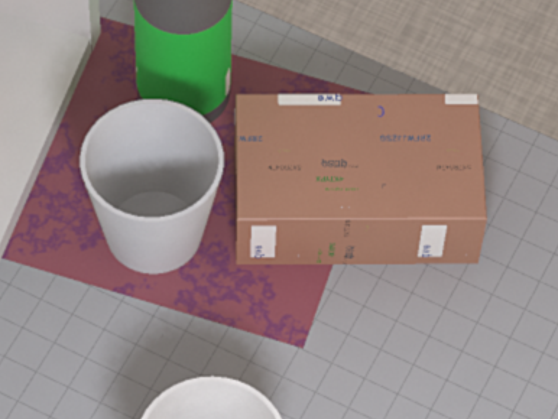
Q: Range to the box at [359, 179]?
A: 1.64 m
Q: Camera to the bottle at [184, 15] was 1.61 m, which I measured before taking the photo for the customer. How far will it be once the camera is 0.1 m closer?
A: 1.51 m
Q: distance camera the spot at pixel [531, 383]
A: 1.64 m
